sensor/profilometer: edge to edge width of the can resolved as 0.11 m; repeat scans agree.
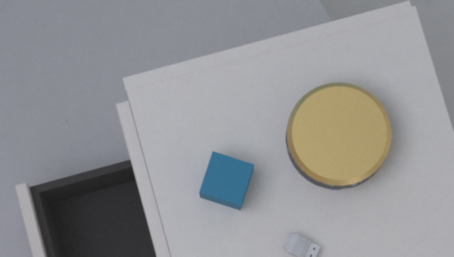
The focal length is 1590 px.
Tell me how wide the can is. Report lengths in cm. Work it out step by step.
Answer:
Real span = 11.0 cm (as stated)
Answer: 11.0 cm
